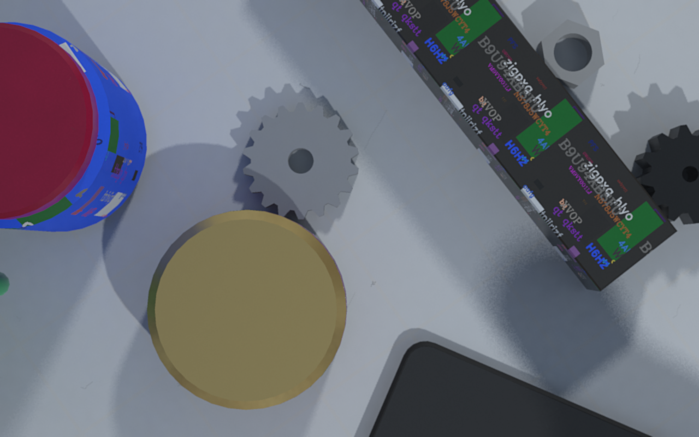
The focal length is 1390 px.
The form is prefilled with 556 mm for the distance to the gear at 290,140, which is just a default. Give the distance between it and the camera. 614 mm
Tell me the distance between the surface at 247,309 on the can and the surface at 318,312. 30 mm
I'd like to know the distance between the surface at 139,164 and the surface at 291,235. 76 mm
